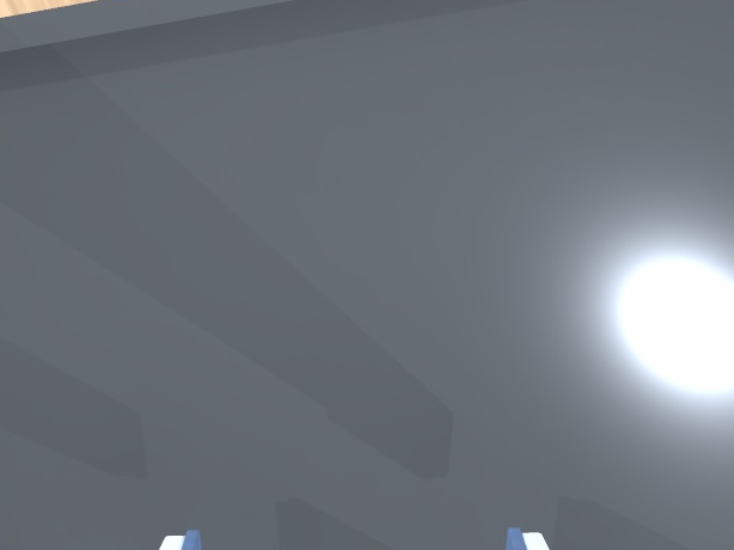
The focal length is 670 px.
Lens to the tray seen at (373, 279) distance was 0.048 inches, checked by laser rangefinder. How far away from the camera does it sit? I think there's been a mix-up: it looks like 4.9 inches, not 0.048 inches.
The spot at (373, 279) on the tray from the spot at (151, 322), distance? 1.7 inches
